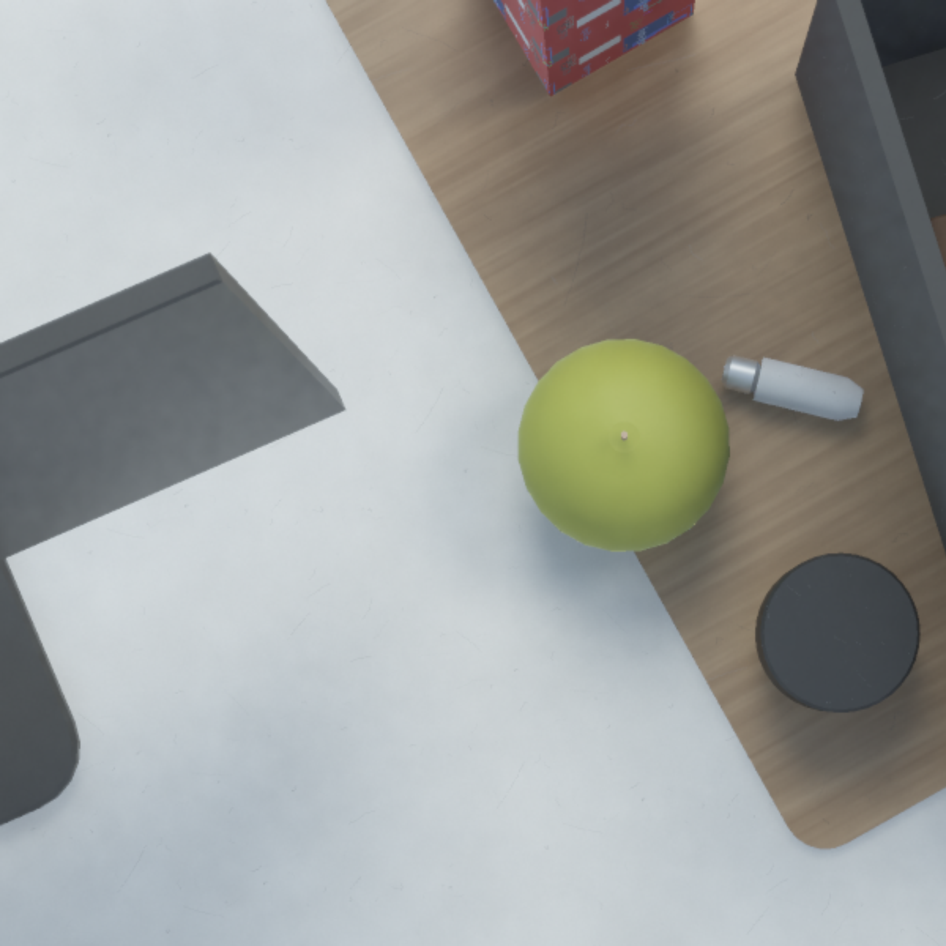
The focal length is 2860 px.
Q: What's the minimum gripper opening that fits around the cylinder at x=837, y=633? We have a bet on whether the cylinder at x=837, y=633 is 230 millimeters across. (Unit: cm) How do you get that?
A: Distance from the camera ≈ 108.8 cm
Opposite edges: (756, 633), (919, 633)
Size in pixels = 919 - 756 = 163 px
Physical size = distance from the camera * size in pixels / focal length = 108.8 * 163 / 2860 = 6.2 cm
